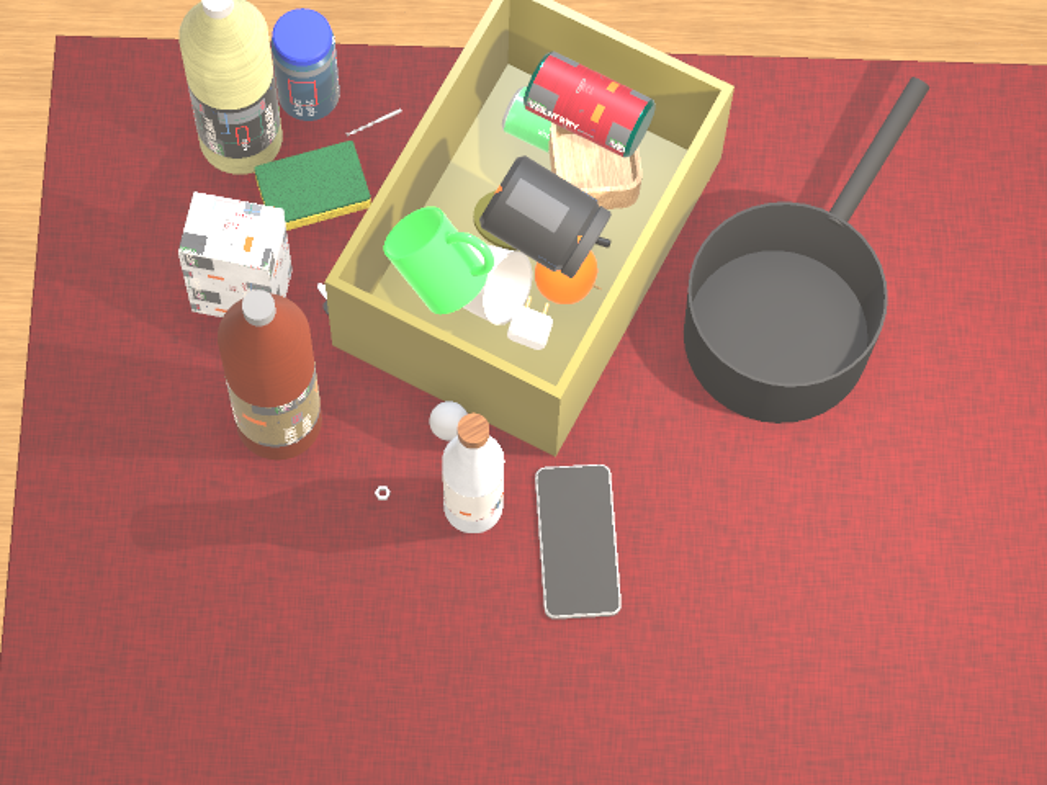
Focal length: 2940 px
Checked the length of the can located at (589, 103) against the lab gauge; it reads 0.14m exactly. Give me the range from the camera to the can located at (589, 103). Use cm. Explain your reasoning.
True size = 14.0 cm (as stated)
Opposite edges: (532, 76), (645, 131)
Size in the image = √((645 − 532)² + (131 − 76)²) = 126 px
Distance = focal length × true size ÷ size in the image = 2940 × 14.0 ÷ 126 = 326.7 cm
